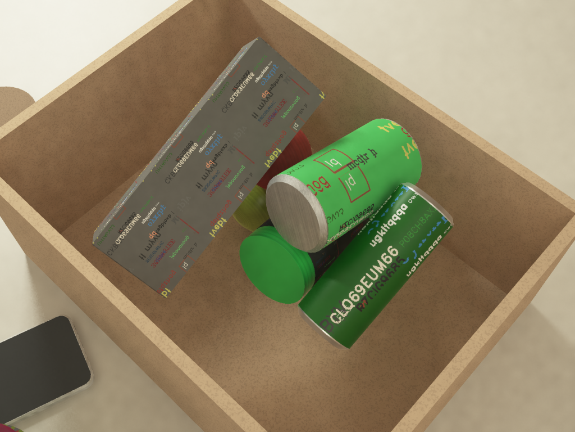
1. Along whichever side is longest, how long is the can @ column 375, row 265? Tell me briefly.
Maybe 133 millimeters.
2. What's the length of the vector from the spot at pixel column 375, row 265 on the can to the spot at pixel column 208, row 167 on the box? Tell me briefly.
~148 millimeters
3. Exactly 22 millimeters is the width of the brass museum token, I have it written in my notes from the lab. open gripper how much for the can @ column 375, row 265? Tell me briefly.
It's about 52 millimeters across.
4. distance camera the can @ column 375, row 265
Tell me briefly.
Depth: 555 millimeters.
